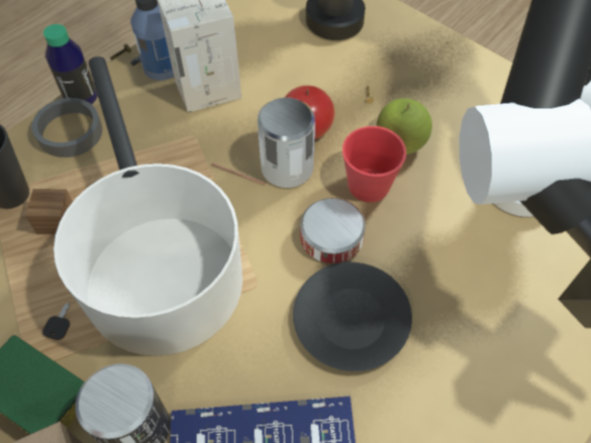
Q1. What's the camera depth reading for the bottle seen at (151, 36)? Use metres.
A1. 0.96 m

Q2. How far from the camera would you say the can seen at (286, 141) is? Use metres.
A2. 0.84 m

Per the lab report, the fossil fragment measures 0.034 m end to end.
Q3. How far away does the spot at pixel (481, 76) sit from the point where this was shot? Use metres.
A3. 1.04 m

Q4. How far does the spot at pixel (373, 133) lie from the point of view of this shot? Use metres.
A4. 0.89 m

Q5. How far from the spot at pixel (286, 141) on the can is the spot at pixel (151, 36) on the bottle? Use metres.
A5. 0.29 m

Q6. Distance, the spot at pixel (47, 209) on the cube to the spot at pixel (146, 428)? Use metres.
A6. 0.33 m

